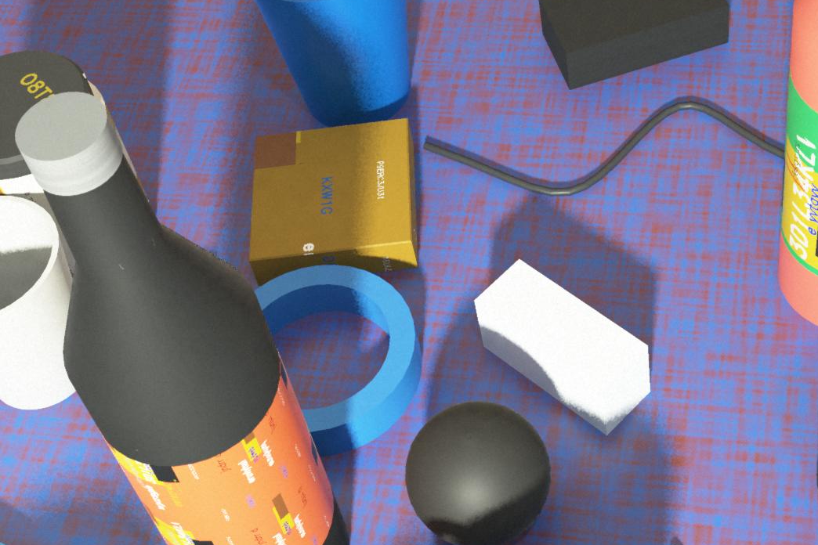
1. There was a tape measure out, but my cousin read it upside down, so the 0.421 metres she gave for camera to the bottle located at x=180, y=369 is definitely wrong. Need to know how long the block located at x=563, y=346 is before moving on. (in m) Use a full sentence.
The longest visible dimension of the block located at x=563, y=346 is 0.093 metres.
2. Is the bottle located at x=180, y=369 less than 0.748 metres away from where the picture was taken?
yes
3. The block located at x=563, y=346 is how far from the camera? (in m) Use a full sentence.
In camera coordinates, the block located at x=563, y=346 has a depth of 0.723 metres.
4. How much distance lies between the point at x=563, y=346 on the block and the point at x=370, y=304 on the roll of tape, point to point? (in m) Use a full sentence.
Measured in 3D, the distance from the point at x=563, y=346 on the block to the point at x=370, y=304 on the roll of tape is 0.113 metres.
